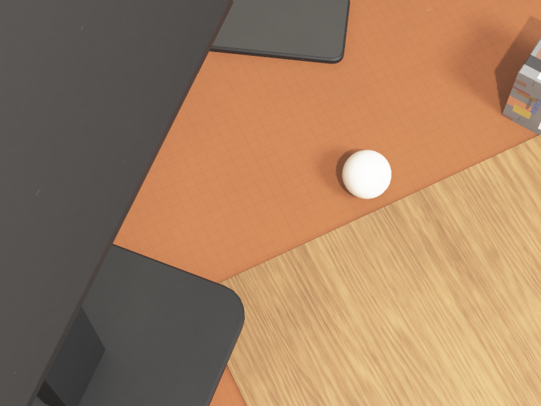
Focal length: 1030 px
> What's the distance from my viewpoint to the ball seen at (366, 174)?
Roughly 82.5 cm.
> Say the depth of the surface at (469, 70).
It's 90.9 cm away.
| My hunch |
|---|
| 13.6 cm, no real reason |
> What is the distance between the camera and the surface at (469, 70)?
90.9 cm from the camera.
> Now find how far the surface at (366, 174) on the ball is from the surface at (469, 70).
Around 16.1 cm.
